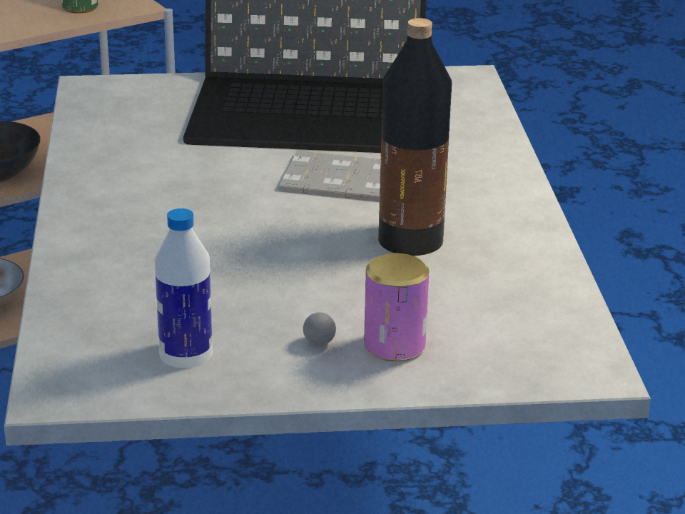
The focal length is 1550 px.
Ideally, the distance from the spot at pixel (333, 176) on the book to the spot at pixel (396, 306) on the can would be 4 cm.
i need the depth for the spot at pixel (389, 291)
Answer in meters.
approx. 1.78 m

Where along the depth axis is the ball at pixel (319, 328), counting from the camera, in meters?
approx. 1.84 m

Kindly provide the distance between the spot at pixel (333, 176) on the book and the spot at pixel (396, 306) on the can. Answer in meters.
approx. 0.48 m

